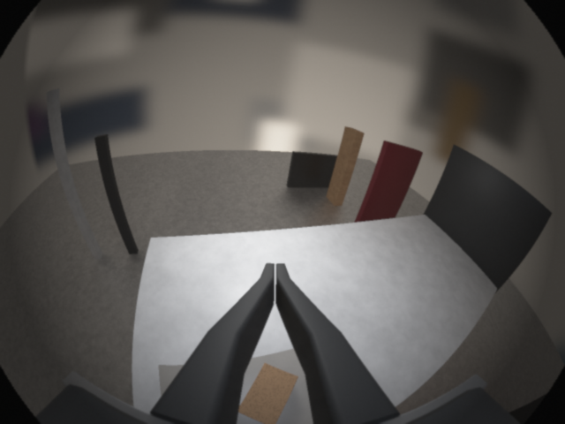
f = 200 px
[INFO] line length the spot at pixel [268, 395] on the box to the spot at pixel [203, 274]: 38.3cm
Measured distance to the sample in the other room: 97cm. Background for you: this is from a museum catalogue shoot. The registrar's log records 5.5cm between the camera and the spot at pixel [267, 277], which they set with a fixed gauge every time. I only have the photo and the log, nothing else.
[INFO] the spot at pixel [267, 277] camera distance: 5.5cm
